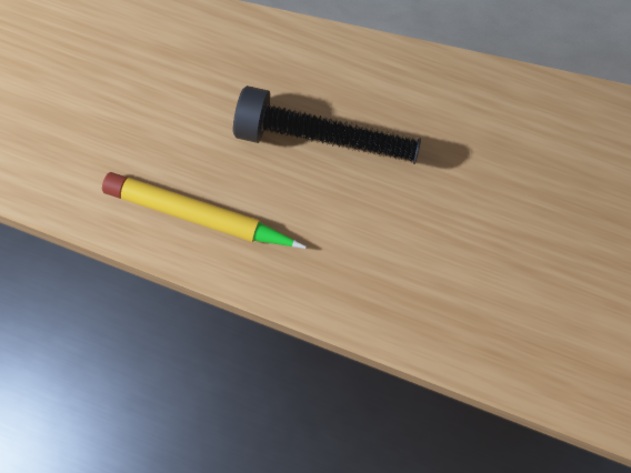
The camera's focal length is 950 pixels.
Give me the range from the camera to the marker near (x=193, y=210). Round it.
About 21 inches.
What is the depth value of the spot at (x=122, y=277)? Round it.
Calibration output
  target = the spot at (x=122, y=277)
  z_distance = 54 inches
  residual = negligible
The depth is 54 inches.
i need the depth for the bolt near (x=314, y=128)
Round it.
21 inches.
